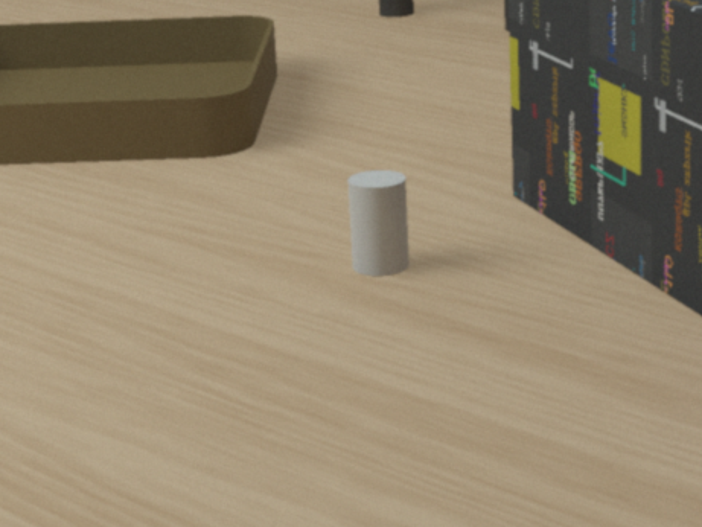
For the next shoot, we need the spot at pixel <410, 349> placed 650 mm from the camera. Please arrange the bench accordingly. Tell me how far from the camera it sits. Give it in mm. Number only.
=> 523
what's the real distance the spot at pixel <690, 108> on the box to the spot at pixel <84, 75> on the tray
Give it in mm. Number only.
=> 363
